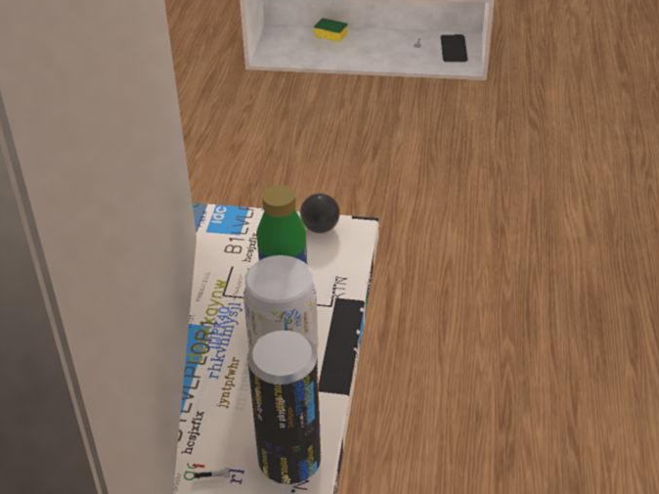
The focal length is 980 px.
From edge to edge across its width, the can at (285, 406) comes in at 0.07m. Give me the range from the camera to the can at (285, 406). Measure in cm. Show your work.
Actual size ≈ 7.0 cm (your figure)
Endpoints: (252, 409), (319, 406)
Apparent size = √((319 − 252)² + (409 − 406)²) = 67 px
Depth = focal length × actual size / apparent size = 980 × 7.0 / 67 = 102.4 cm
